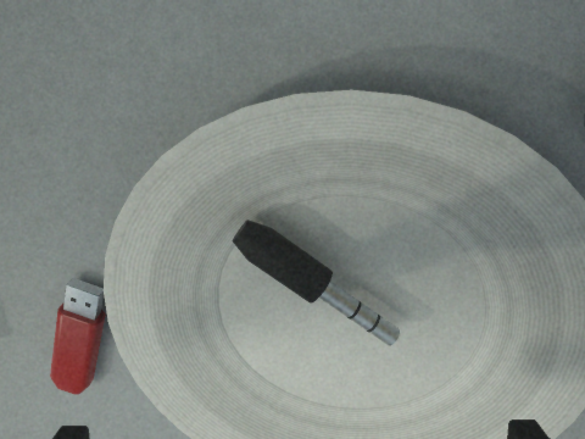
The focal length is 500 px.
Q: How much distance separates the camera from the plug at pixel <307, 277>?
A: The depth is 14.6 cm.
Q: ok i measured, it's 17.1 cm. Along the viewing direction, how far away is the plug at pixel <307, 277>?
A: That's given as 17.1 cm.
